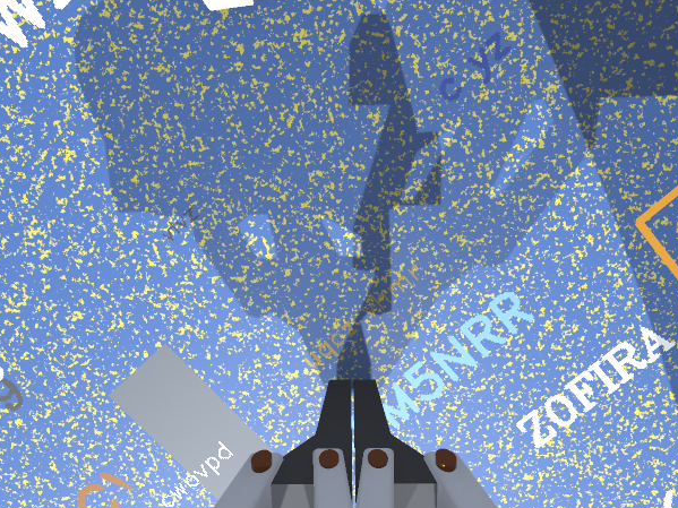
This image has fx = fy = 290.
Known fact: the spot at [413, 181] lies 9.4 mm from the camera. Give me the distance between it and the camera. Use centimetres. Roughly 9.4 cm. The 9.4 mm figure must have the wrong number or unit.
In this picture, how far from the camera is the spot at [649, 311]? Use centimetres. Approx. 9.7 cm.
